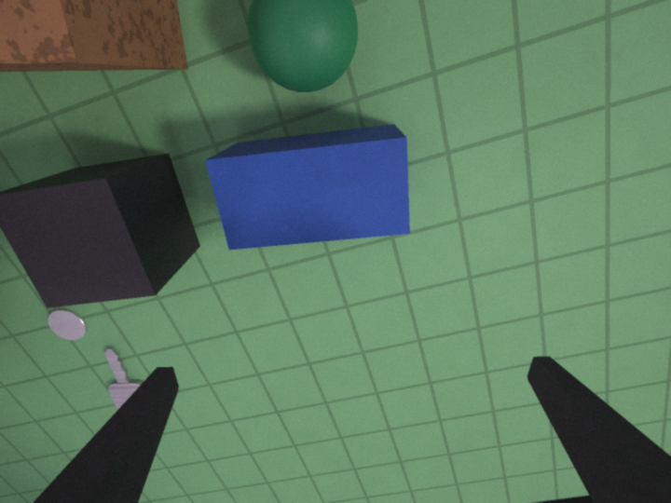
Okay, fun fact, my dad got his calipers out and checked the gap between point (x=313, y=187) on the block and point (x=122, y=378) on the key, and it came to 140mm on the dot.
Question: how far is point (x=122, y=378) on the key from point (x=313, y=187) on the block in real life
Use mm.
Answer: 140mm

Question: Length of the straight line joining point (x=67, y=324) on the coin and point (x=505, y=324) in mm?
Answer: 187mm

